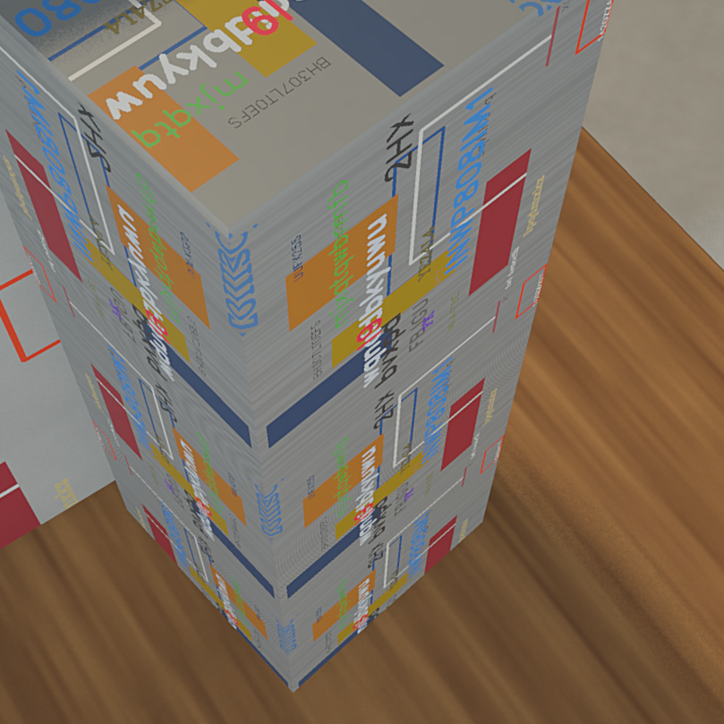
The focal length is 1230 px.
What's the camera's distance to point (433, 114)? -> Approximately 163 mm.
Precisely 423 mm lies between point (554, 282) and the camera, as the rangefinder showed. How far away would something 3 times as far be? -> 1269 mm.
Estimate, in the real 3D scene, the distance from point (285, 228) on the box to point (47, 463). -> Approximately 205 mm.
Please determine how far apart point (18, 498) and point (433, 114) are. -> Approximately 223 mm.
